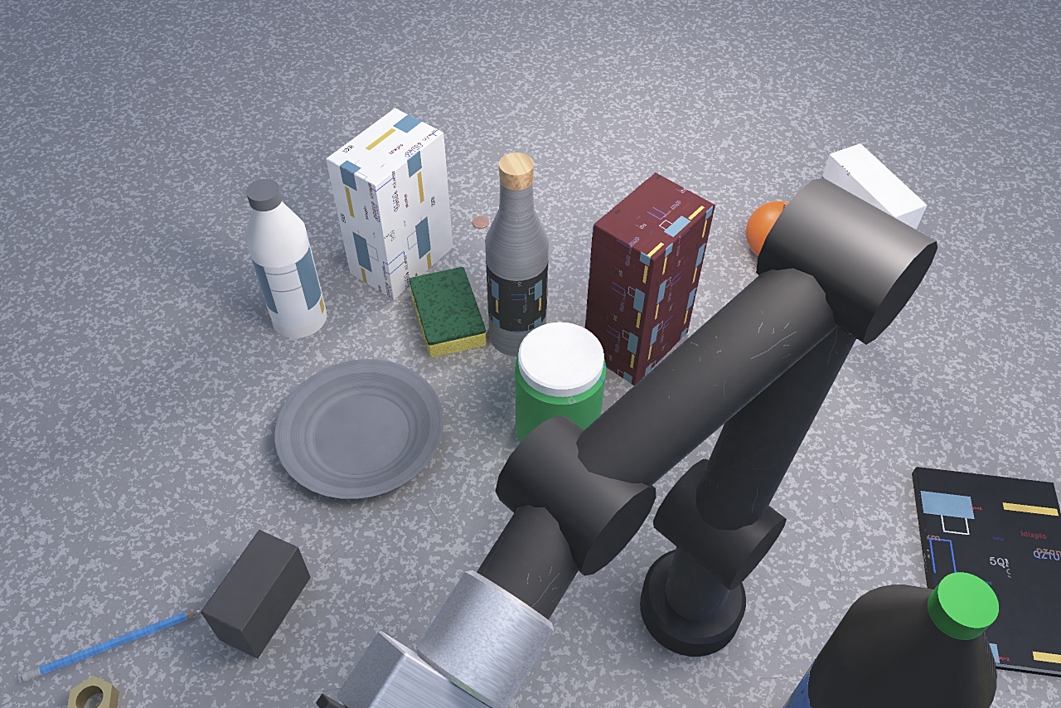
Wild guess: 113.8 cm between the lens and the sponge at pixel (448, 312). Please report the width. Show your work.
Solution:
Depth: about 97.1 cm
Endpoints: (418, 320), (475, 303)
Size in pixels = sqrt((475 - 418)^2 + (320 - 303)^2) = 59 px
Focal length: about 940 px
Actual size = depth * size in pixels / focal length = 97.1 * 59 / 940 = 6.1 cm
